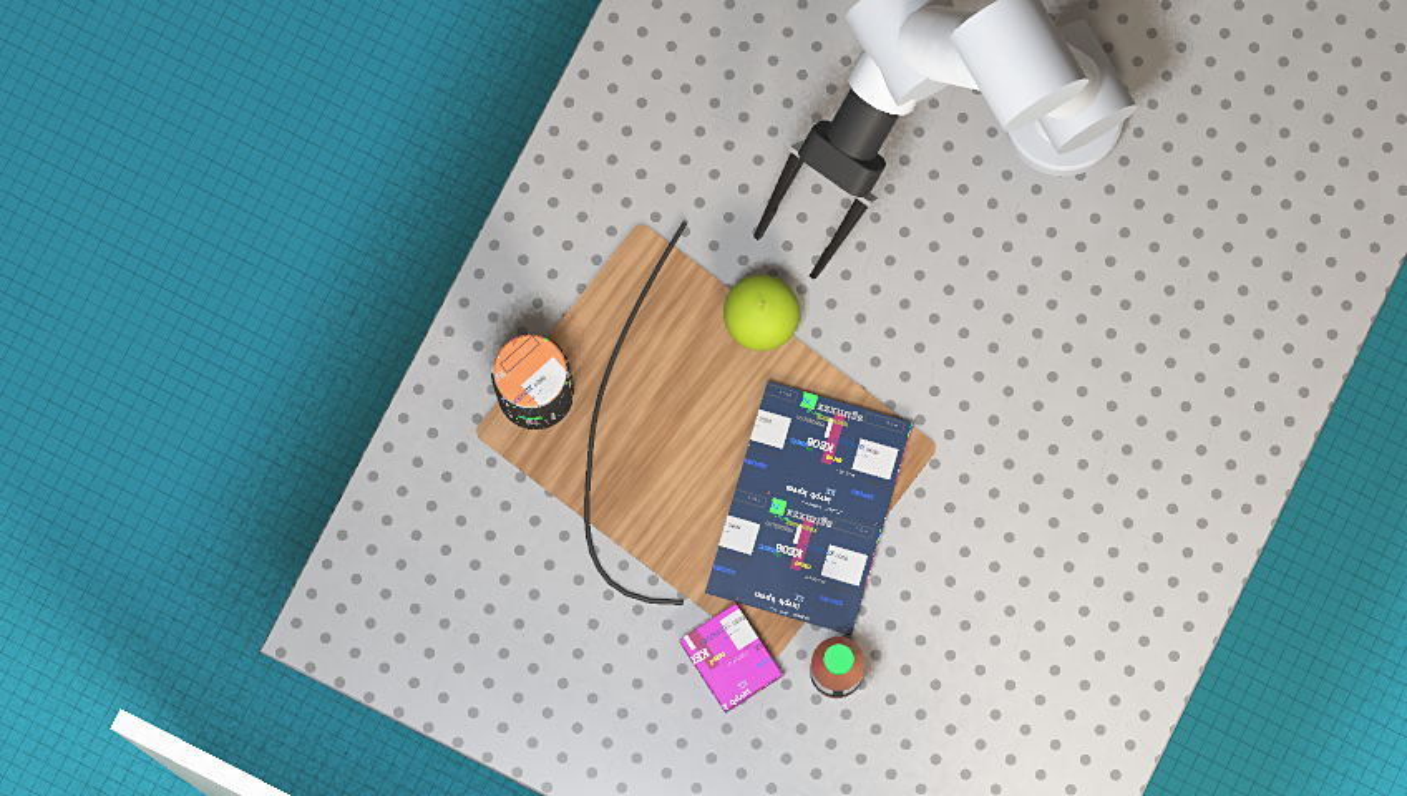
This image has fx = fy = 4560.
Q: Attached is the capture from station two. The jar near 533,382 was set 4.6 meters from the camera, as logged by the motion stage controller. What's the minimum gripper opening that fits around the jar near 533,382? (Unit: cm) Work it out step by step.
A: Distance from the camera ≈ 460.0 cm (given)
Edges: (495, 392), (570, 371)
Span in pixels = sqrt((570 - 495)^2 + (392 - 371)^2) = 78 px
Actual span = distance from the camera * span in pixels / focal length = 460.0 * 78 / 4560 = 7.9 cm
